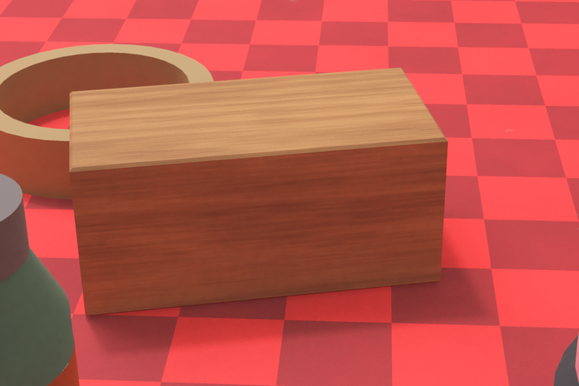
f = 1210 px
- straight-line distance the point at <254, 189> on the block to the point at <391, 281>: 5.8cm.
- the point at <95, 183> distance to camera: 35.6cm.
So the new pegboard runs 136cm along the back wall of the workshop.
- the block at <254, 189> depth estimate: 36.5cm.
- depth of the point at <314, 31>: 59.5cm.
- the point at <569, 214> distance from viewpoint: 43.1cm.
